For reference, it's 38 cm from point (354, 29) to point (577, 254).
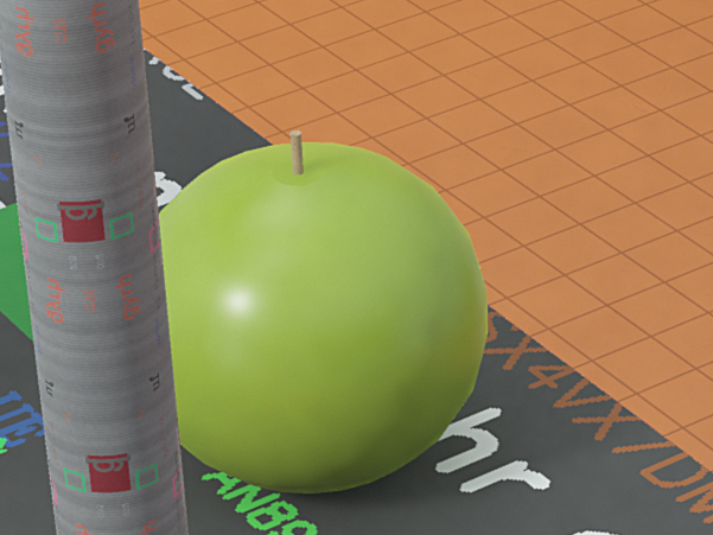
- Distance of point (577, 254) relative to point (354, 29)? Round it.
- 38 cm
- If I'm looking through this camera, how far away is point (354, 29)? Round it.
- 247 cm
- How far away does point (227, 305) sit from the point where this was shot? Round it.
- 71 cm
